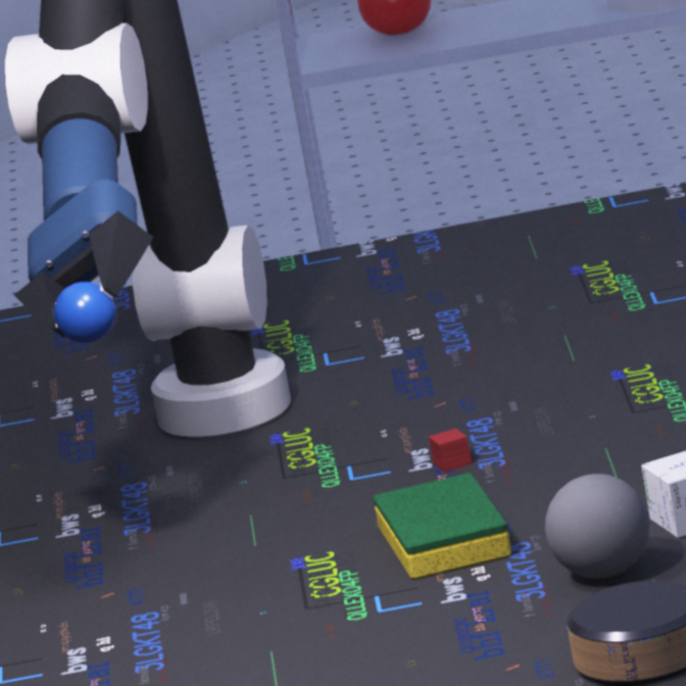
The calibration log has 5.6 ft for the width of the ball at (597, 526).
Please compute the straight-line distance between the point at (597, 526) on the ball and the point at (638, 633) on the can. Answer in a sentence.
I get 0.5 ft.
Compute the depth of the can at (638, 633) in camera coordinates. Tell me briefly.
Somewhere near 9.6 ft.
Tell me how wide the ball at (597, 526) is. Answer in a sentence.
That 5.6 ft doesn't fit this picture. I'd estimate 0.2 ft.
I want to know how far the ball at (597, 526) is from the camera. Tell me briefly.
Depth: 10.1 ft.
